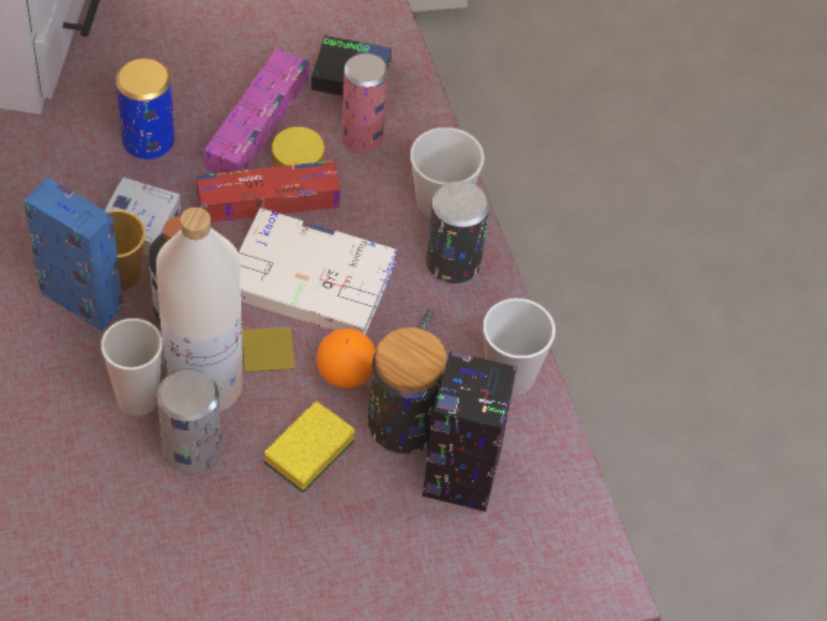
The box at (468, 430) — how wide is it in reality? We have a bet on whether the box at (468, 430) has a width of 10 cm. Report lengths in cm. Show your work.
Distance ≈ 197.2 cm
Endpoints: (432, 423), (502, 439)
Size in the image = √((502 - 432)² + (439 - 423)²) = 72 px
Focal length ≈ 1910 px
Physical size = distance × size in the image / focal length = 197.2 × 72 / 1910 = 7.4 cm
